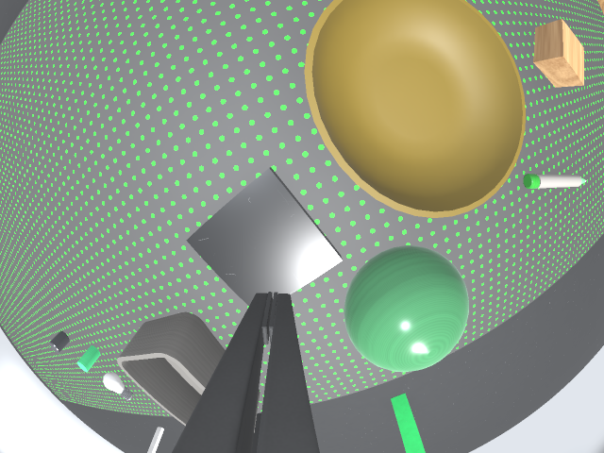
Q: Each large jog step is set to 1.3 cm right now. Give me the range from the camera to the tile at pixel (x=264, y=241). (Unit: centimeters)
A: ~13.2 centimeters
